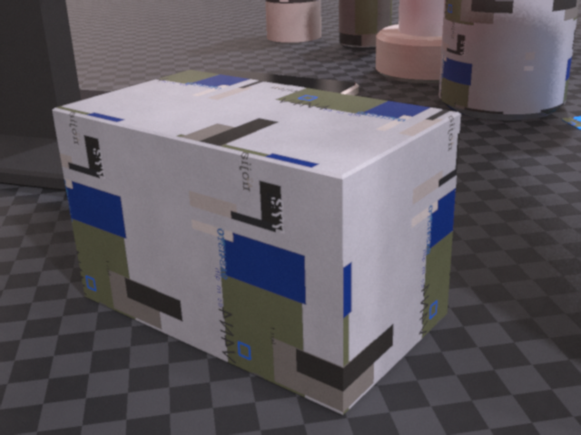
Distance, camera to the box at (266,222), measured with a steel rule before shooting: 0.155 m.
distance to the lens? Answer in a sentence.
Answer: No need to estimate: it's 0.155 m.
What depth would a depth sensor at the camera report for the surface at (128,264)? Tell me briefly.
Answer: 0.193 m from the camera.
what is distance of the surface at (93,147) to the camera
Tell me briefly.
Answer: 0.184 m from the camera.
